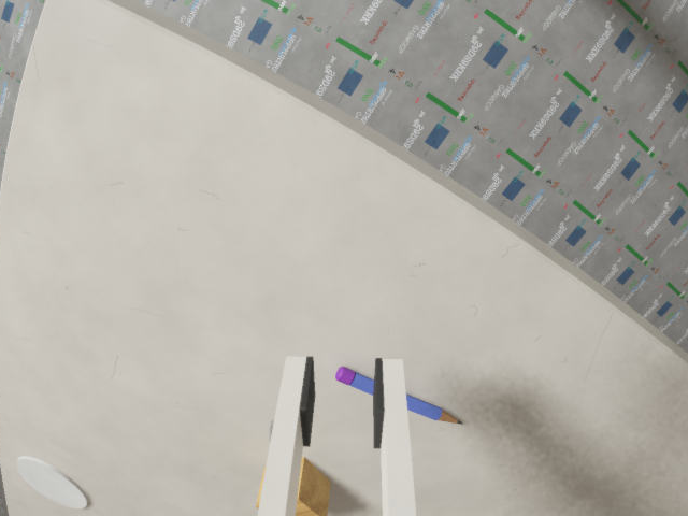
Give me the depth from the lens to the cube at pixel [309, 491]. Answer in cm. around 29.9 centimetres
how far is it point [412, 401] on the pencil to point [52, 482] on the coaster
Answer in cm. around 40.4 centimetres
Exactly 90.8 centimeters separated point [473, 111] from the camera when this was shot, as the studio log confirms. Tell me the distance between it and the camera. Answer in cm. 90.8 centimetres
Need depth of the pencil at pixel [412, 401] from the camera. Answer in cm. around 26.9 centimetres
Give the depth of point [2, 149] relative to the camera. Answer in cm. around 100.5 centimetres
